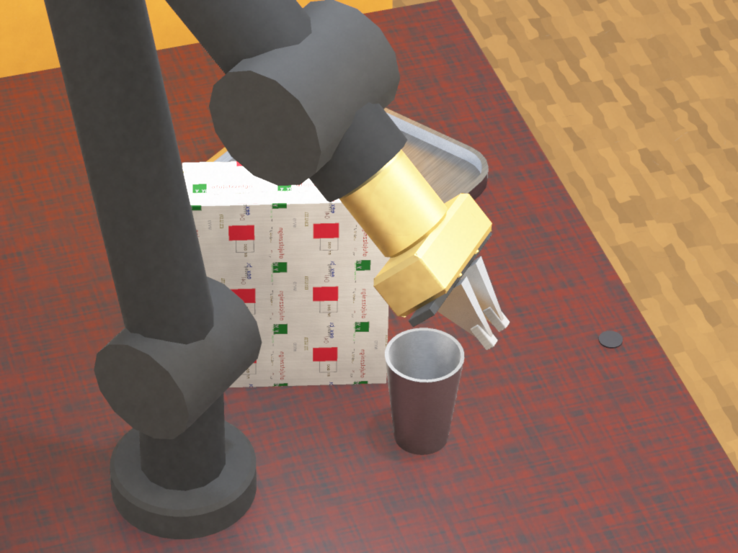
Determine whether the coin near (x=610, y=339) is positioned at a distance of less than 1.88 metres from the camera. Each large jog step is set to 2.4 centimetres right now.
No.
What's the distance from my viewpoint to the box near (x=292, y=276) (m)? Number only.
2.16
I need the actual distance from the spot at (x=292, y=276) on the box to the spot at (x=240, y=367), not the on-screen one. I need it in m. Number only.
0.14
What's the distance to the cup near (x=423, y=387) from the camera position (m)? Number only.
2.12
